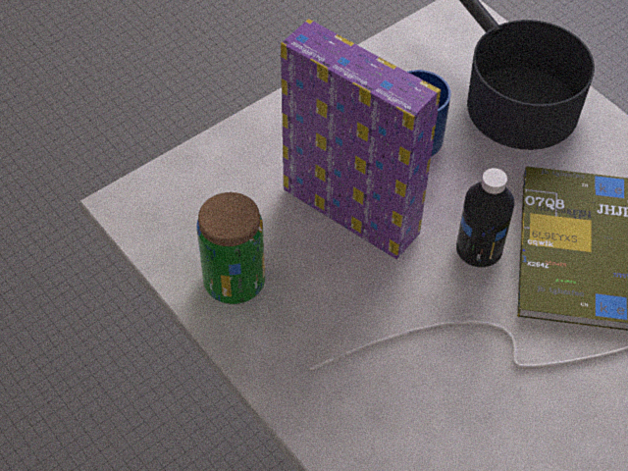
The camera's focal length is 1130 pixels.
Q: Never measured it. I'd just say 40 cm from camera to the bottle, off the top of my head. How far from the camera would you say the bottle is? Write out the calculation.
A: Real size: about 6.0 cm
Endpoints: (462, 211), (509, 223)
Size in the image = sqrt((509 - 462)^2 + (223 - 211)^2) = 49 px
Distance from the camera = focal length * real size / size in the image = 1130 * 6.0 / 49 = 138.4 cm
